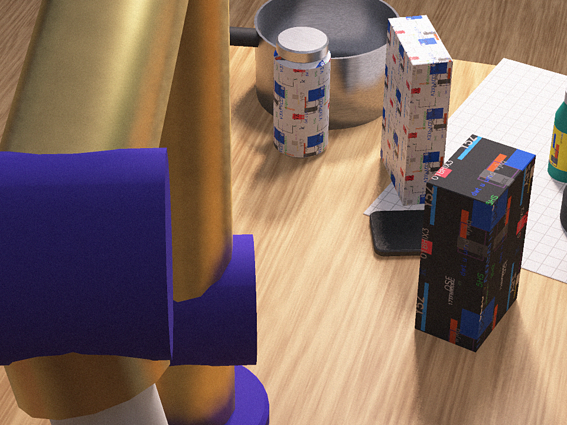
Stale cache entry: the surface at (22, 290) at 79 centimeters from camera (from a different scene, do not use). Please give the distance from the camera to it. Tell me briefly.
Estimated at 68 centimeters.

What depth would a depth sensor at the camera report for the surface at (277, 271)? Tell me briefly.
146 centimeters from the camera.

